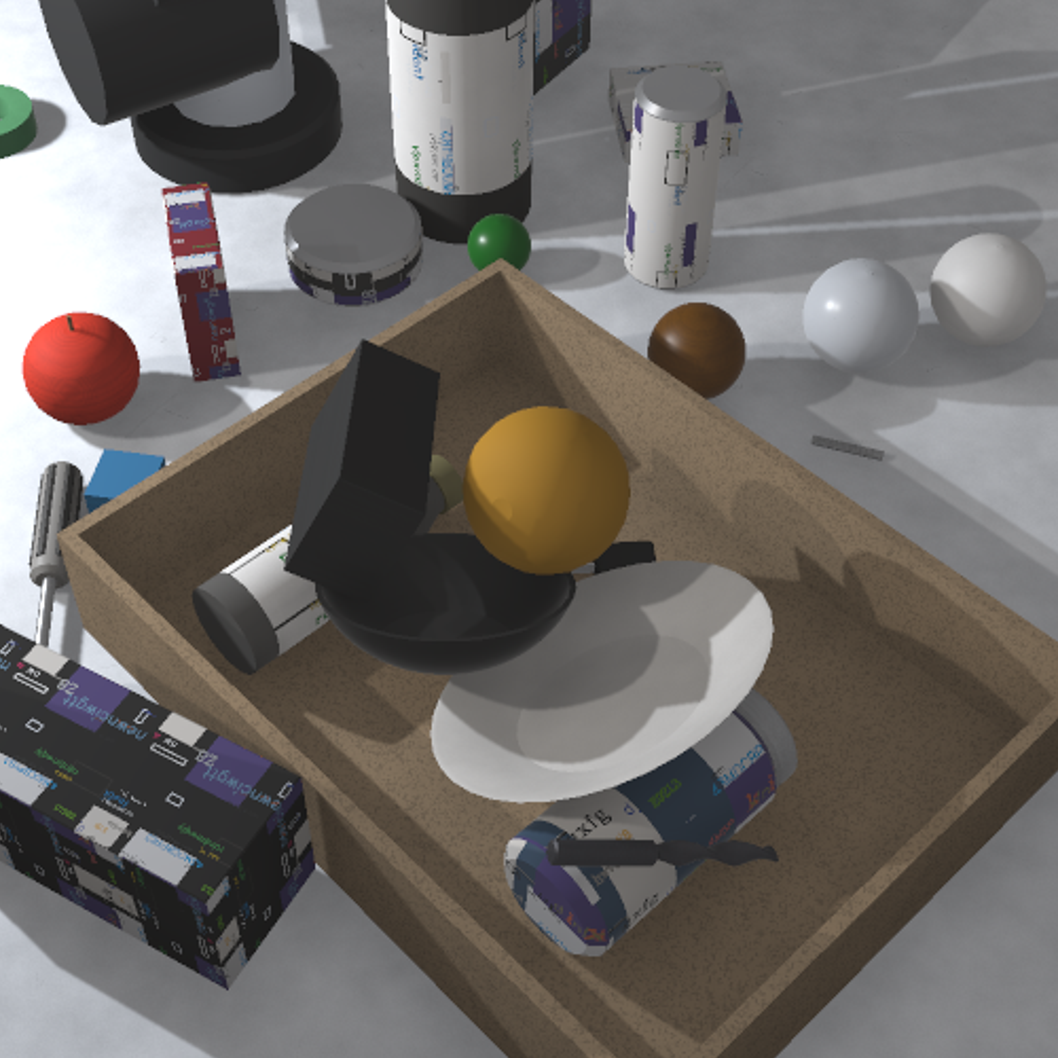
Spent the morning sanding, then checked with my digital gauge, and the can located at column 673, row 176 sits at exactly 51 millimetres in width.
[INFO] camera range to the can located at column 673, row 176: 1039 millimetres
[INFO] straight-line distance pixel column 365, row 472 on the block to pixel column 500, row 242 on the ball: 316 millimetres
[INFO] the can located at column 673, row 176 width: 51 millimetres
